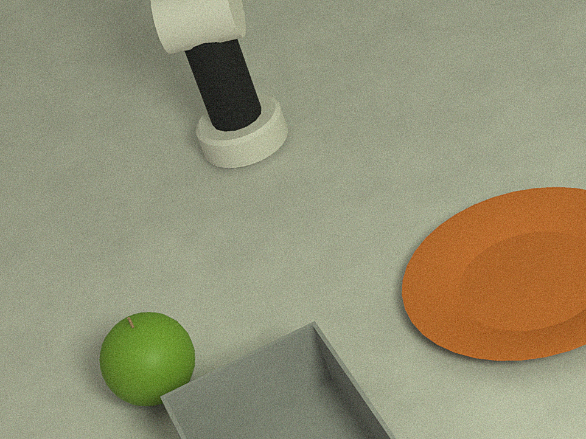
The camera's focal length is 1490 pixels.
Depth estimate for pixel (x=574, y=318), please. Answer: 116.4 cm
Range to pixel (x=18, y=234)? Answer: 148.3 cm
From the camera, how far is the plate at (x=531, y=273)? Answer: 122.1 cm
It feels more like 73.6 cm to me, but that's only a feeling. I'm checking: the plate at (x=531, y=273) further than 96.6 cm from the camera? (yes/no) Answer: yes
